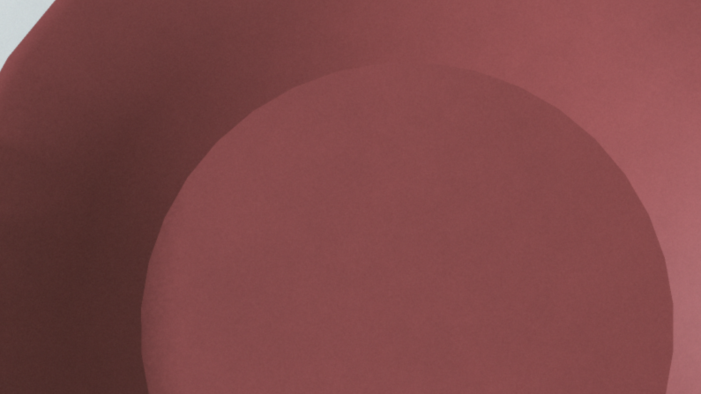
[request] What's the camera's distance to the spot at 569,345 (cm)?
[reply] 41.7 centimeters
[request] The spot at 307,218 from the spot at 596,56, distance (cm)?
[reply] 6.4 centimeters
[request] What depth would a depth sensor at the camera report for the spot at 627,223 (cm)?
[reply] 41.7 centimeters
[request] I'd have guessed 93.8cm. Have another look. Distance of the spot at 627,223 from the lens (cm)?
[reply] 41.7 centimeters
